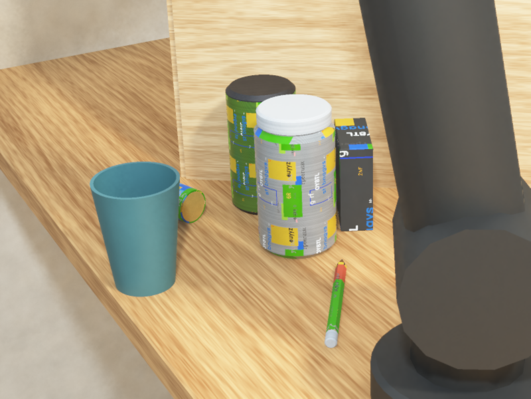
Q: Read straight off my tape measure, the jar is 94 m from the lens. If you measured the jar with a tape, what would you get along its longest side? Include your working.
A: 94 m can't be right, so I'll go by the picture.
Depth ≈ 93.9 cm
Endpoints: (293, 94), (296, 258)
Apparent span = √((296 - 293)² + (258 - 94)²) = 164 px
Focal length ≈ 1070 px
Actual span = depth · apparent span / focal length = 93.9 · 164 / 1070 = 14.4 cm
